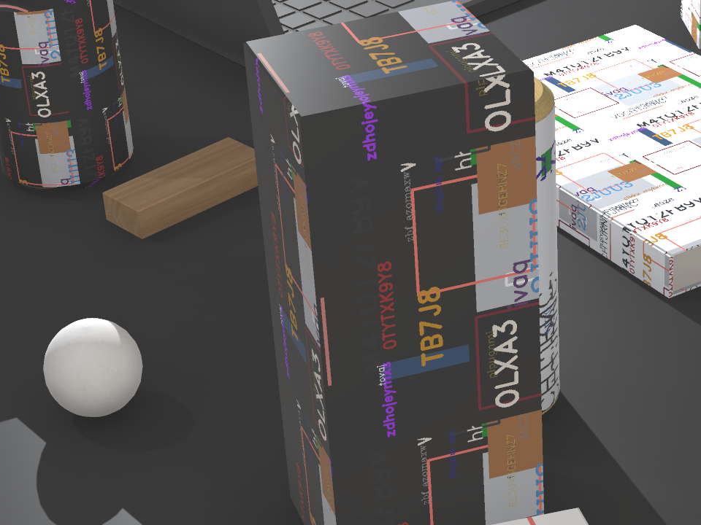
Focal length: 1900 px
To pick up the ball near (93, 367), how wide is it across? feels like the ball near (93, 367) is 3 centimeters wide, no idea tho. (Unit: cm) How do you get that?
Distance from the camera ≈ 75.5 cm
Edges: (43, 367), (142, 367)
Size in the image = 142 − 43 = 99 px
Real size = distance from the camera × size in the image ÷ focal length = 75.5 × 99 ÷ 1900 = 3.9 cm
